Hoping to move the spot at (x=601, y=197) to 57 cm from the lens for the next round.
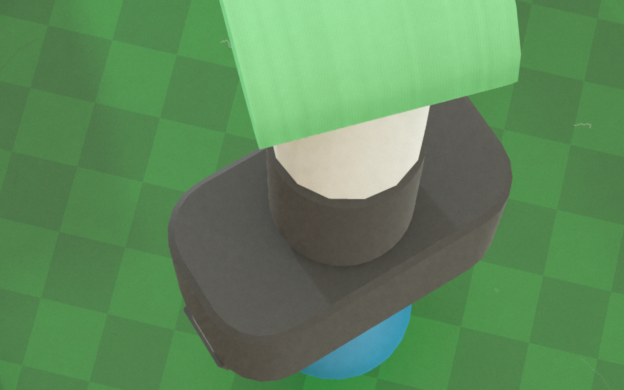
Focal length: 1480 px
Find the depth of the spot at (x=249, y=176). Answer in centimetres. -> 44.4 centimetres
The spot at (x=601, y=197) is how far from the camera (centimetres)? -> 65.4 centimetres
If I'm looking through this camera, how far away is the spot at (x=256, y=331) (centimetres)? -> 42.7 centimetres
